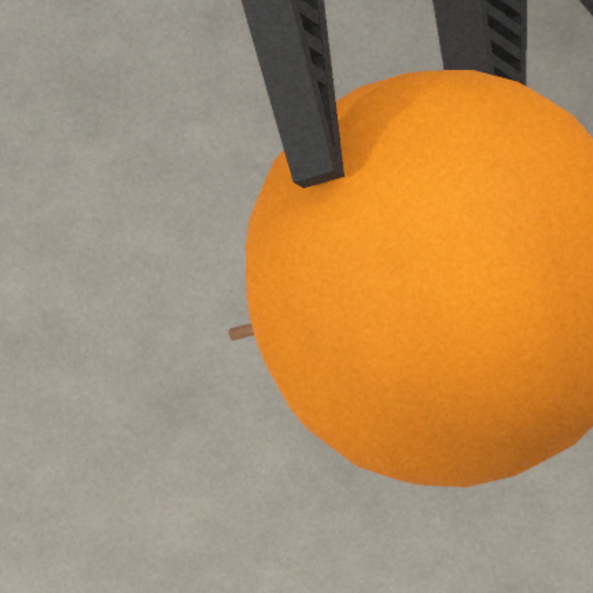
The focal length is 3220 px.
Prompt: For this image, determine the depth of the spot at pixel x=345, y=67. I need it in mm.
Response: 2091 millimeters from the camera.

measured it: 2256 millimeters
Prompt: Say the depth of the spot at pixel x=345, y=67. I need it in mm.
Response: It's 2256 millimeters.

